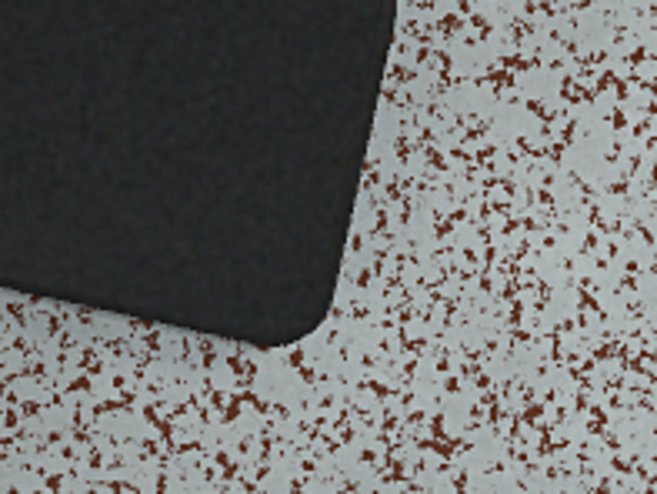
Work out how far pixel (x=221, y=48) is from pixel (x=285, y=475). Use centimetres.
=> 7.4
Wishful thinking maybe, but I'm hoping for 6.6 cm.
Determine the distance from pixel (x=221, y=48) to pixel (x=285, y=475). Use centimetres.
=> 7.4
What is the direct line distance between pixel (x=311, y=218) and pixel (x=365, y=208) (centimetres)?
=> 1.1
